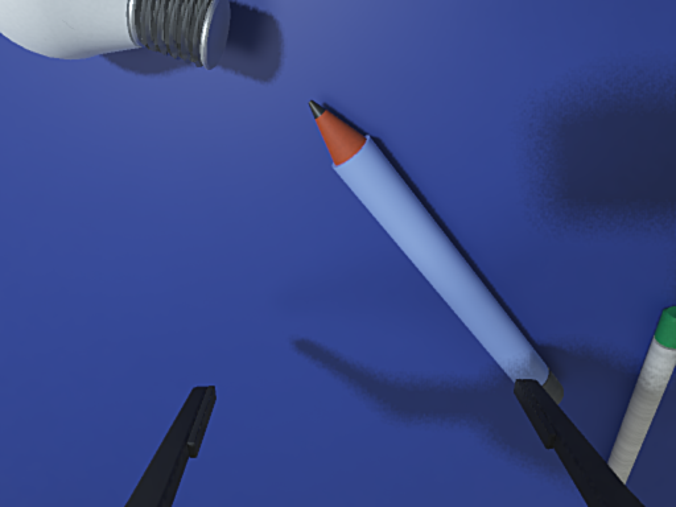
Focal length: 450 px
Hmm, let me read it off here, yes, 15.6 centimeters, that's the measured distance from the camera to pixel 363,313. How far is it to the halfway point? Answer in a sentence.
That would be 7.8 centimeters.
